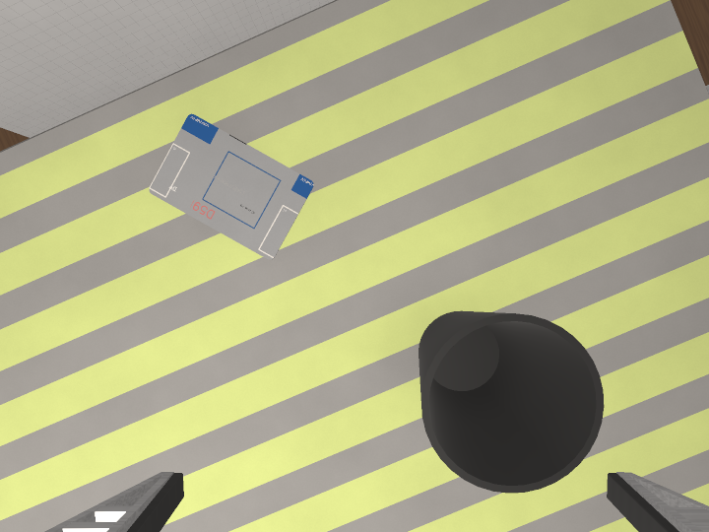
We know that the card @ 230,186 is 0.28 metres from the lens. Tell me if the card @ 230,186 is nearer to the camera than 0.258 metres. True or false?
false

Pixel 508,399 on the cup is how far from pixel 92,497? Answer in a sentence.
I get 0.306 metres.

